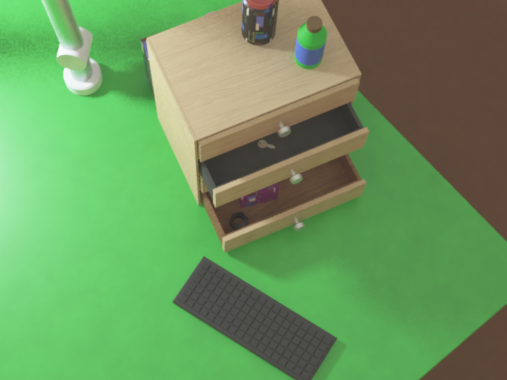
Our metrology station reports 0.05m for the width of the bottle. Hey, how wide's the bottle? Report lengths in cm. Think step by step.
Physical size = 5.0 cm (from the question)
So the width is 5.0 cm.
